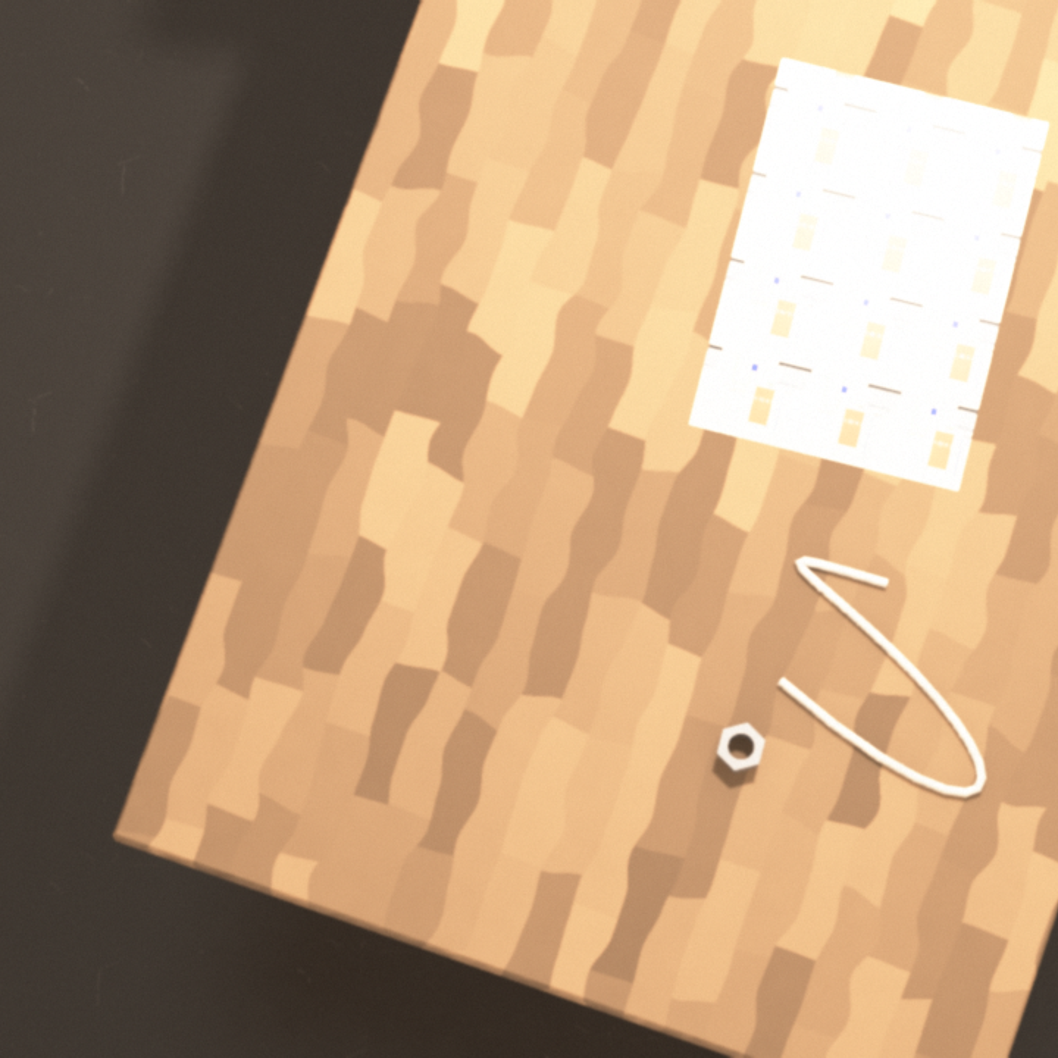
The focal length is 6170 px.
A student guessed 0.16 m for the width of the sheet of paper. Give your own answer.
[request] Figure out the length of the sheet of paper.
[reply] about 0.29 m
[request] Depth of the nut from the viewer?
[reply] about 4.62 m
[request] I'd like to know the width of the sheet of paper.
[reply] about 0.21 m
